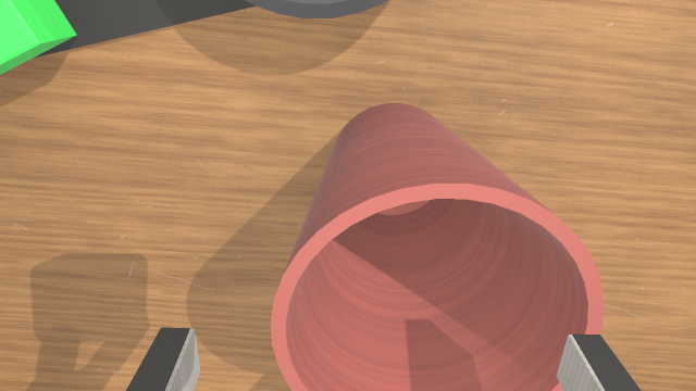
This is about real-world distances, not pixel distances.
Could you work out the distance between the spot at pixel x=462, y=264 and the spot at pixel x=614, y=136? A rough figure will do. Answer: about 0.08m
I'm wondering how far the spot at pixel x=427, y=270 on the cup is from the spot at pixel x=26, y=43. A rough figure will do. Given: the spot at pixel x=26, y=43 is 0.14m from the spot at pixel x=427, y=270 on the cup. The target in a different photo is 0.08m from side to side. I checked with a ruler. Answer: 0.14m
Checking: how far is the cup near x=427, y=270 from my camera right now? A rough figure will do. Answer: about 0.16m
